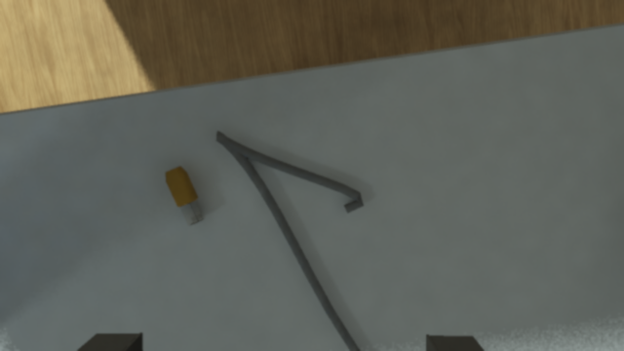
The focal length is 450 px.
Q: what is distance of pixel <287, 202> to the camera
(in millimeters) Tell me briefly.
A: Relative to the camera, pixel <287, 202> sits at a depth of 323 millimetres.
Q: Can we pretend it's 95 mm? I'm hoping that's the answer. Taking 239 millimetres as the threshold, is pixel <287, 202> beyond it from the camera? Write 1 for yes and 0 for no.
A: 1
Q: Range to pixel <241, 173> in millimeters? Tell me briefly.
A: Pixel <241, 173> is at a depth of 319 millimetres.
